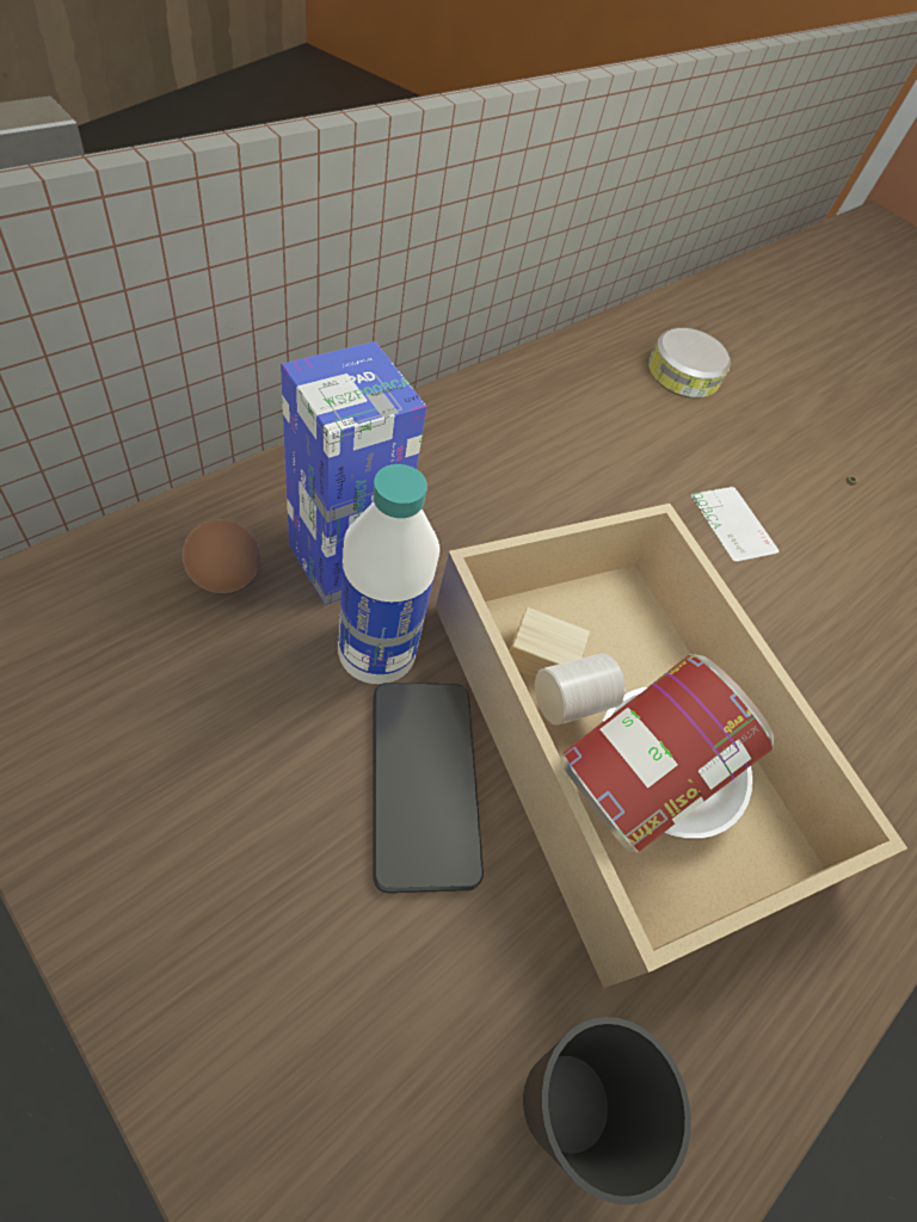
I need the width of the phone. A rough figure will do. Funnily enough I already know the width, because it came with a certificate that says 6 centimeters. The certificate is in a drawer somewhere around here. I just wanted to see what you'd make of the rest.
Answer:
6 centimeters
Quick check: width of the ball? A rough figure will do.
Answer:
4 centimeters
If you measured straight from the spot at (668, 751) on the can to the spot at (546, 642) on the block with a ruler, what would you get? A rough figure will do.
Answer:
13 centimeters
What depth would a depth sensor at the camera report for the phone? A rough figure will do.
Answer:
42 centimeters
